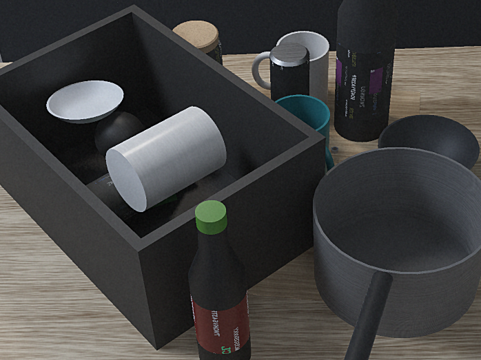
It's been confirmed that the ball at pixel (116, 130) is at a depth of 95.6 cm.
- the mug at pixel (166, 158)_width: 6.3 cm
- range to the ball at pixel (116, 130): 95.6 cm
